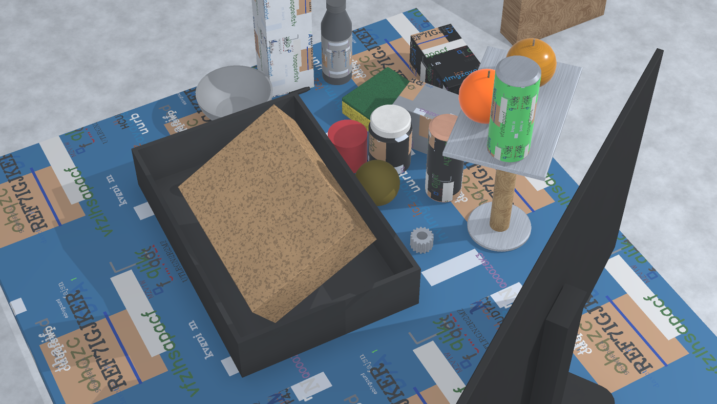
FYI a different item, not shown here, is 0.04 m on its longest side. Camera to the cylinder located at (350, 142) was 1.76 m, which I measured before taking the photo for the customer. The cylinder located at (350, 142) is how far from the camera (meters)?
1.76 m
